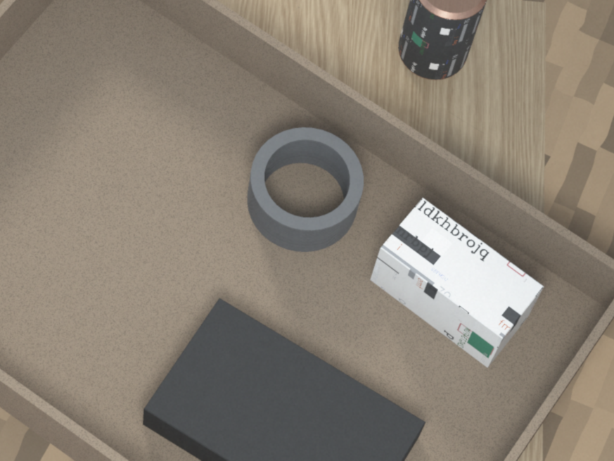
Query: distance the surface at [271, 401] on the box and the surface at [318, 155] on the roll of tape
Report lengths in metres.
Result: about 0.25 m
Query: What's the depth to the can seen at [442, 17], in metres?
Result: about 1.77 m
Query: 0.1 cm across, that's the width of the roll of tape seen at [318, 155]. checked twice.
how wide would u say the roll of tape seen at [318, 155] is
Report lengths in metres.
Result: I think there's been a mix-up: it looks like 0.1 m, not 0.1 cm.
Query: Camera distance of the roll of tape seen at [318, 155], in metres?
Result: about 1.81 m
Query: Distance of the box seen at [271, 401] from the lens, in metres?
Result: about 1.68 m
